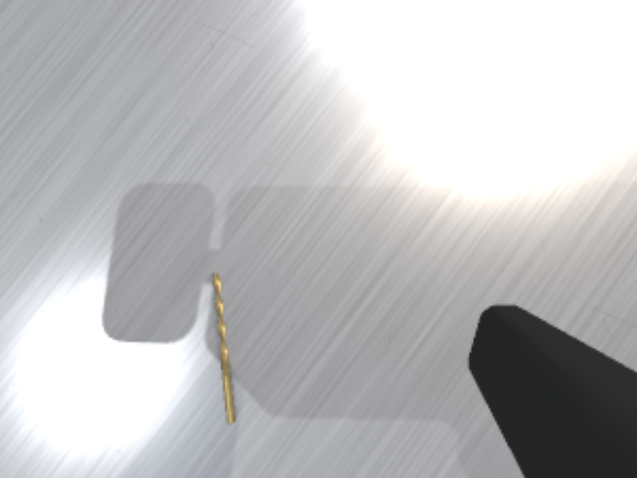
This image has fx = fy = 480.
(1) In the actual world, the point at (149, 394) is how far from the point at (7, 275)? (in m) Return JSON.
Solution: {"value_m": 0.069}
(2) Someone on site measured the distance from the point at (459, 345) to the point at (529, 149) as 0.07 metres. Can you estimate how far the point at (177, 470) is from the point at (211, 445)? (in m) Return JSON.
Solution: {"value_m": 0.014}
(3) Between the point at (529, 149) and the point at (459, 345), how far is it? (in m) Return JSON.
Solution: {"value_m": 0.07}
